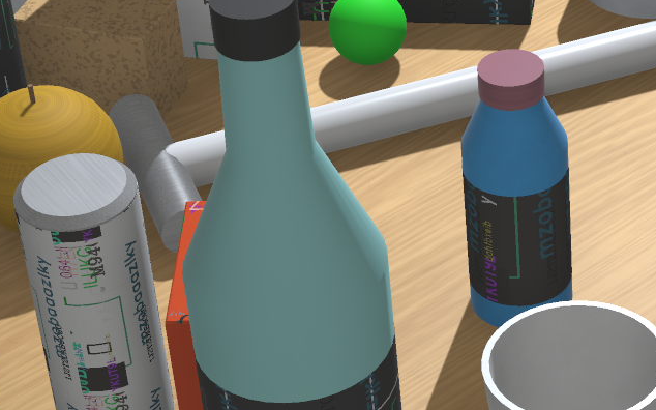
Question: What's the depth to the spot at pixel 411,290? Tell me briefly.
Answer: Depth: 115.7cm.

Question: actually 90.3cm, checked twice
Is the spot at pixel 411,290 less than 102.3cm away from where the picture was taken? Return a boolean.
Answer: True

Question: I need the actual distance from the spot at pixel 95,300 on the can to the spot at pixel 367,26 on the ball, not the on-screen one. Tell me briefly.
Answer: Straight line: 24.9cm.

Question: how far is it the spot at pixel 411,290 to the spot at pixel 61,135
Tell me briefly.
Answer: 14.6cm

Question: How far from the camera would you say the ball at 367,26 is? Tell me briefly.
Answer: 100.5cm.

